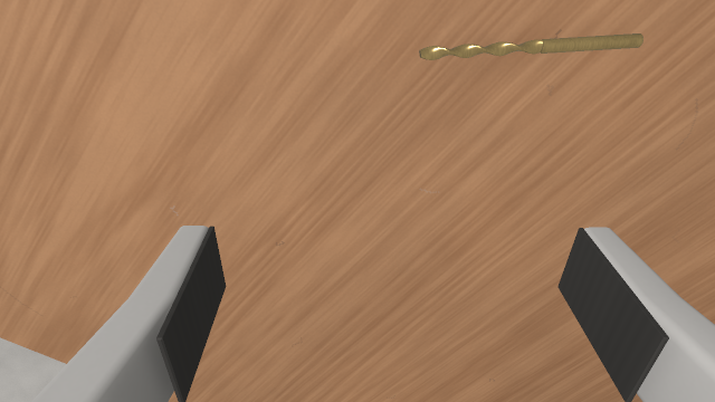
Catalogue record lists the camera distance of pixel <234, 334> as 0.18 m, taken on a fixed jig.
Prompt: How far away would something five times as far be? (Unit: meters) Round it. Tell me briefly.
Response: Going by the figure you gave, it's 0.9 m.

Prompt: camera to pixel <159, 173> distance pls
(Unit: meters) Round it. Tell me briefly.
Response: Relative to the camera, pixel <159, 173> sits at a depth of 0.14 m.

